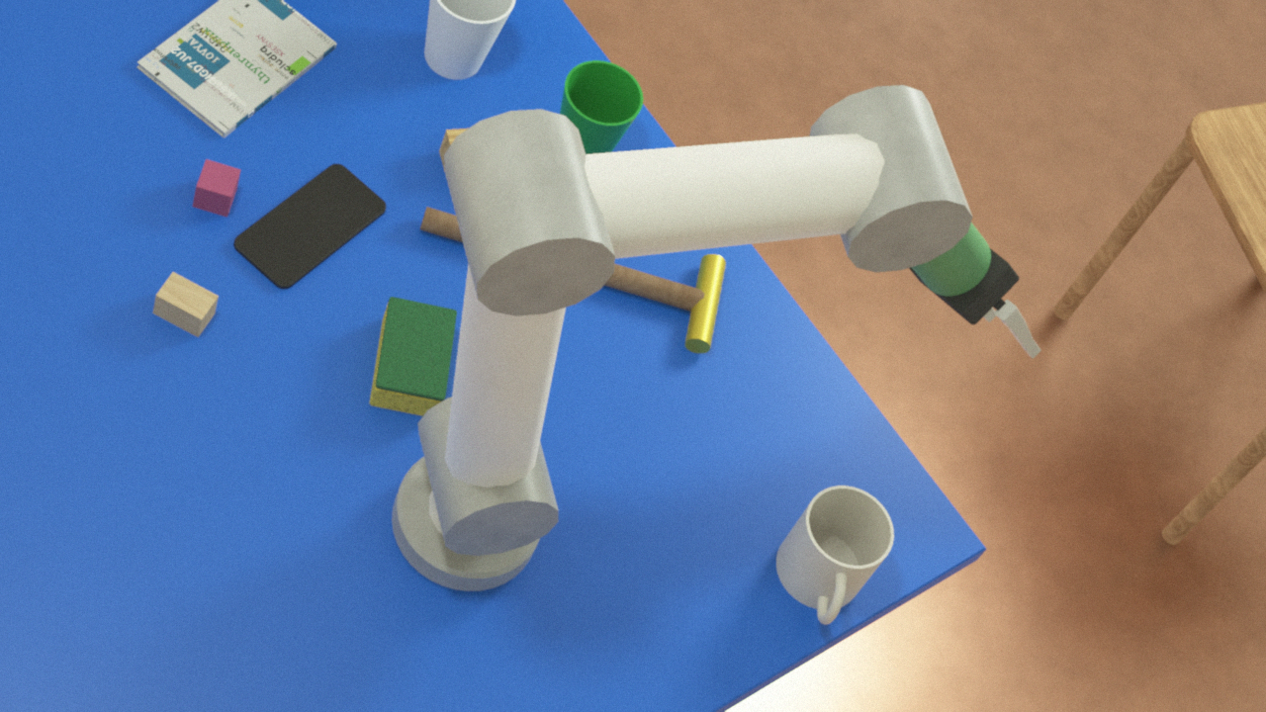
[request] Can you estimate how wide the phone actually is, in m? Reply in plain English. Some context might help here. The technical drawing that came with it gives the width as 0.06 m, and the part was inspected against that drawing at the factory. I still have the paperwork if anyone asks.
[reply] The width across the phone works out to 0.06 m.
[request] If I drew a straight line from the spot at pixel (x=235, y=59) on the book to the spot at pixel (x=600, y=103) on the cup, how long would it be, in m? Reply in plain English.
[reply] The direct distance between the spot at pixel (x=235, y=59) on the book and the spot at pixel (x=600, y=103) on the cup works out to 0.31 m.
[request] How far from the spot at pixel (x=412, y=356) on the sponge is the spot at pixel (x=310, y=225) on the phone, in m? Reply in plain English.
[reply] The vector from the spot at pixel (x=310, y=225) on the phone to the spot at pixel (x=412, y=356) on the sponge has a length of 0.15 m.
